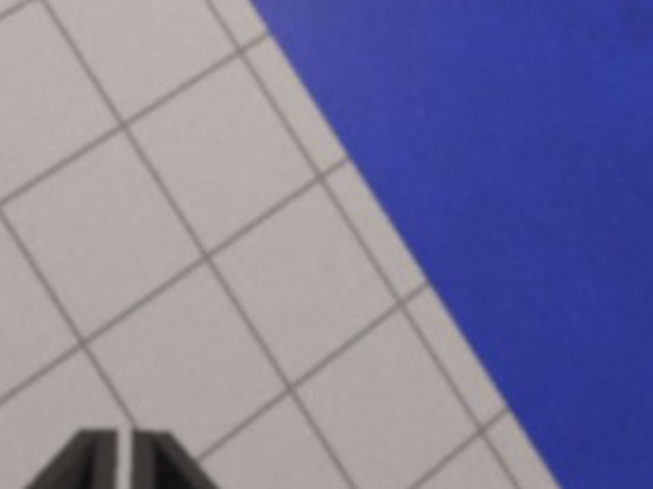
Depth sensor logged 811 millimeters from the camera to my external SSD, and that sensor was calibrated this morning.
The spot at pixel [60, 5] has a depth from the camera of 402 millimeters.
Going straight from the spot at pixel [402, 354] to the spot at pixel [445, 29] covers 111 millimeters.
